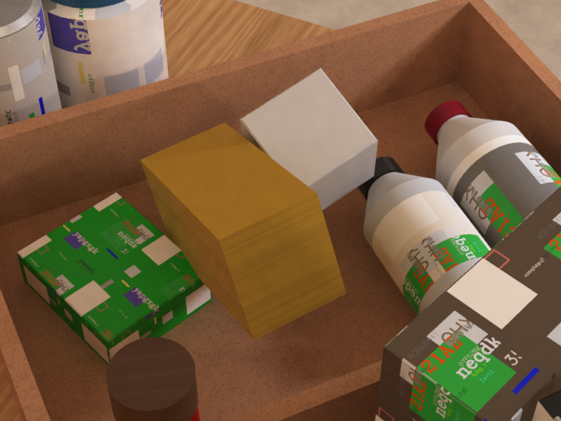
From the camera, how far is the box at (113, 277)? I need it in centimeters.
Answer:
67
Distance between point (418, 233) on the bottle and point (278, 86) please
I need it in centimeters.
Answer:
16
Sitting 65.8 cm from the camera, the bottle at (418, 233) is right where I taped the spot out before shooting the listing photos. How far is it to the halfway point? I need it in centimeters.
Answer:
32.9
